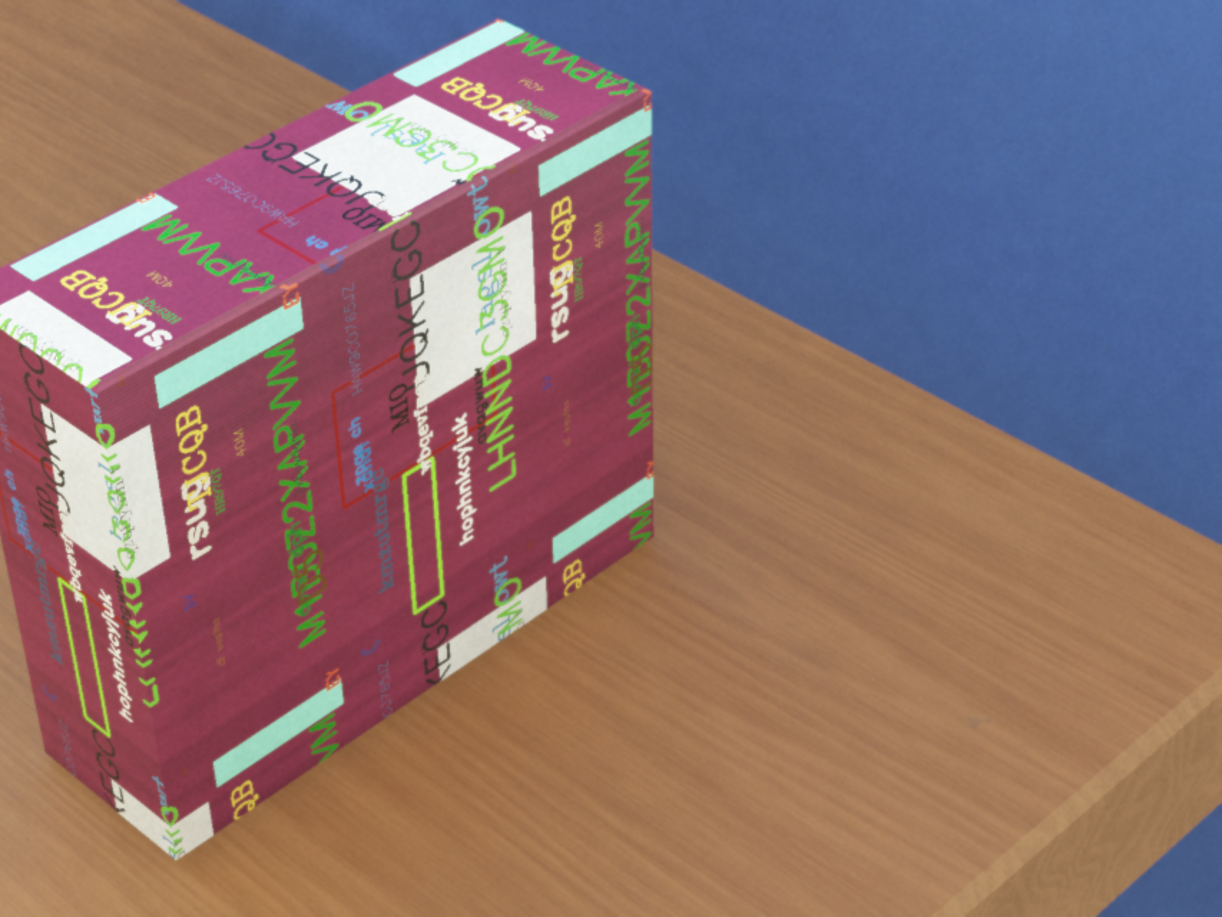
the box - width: 3.7 inches
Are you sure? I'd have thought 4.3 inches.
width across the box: 3.7 inches
